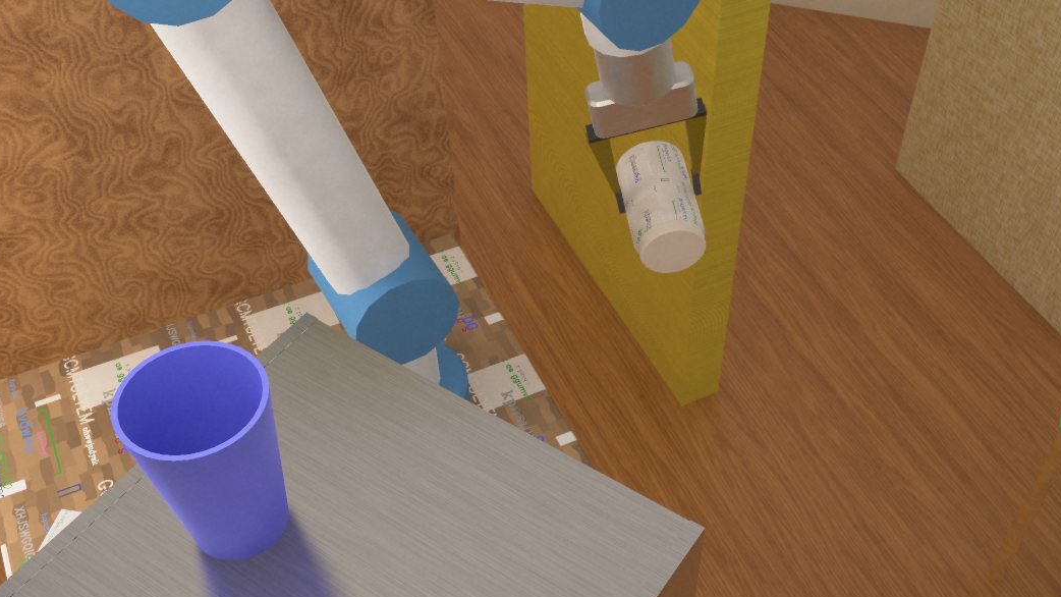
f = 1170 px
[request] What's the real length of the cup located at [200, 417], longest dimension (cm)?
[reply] 11.6 centimetres
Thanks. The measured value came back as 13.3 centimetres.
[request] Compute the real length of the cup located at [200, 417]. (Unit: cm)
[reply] 13.3 centimetres
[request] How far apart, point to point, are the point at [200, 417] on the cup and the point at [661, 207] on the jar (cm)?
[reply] 78.3 centimetres
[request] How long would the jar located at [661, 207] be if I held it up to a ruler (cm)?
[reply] 16.4 centimetres
